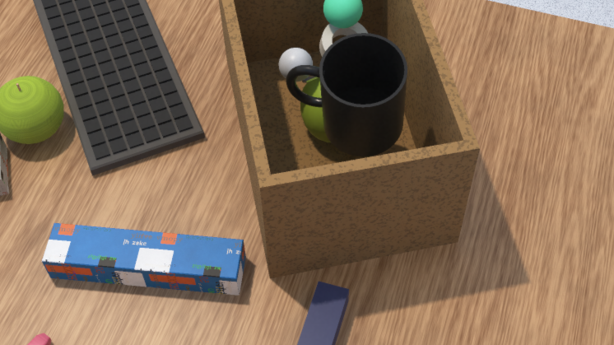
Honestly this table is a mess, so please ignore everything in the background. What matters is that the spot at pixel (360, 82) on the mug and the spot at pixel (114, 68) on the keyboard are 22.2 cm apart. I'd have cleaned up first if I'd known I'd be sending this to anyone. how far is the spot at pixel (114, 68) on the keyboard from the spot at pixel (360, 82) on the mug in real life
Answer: 22.2 cm.
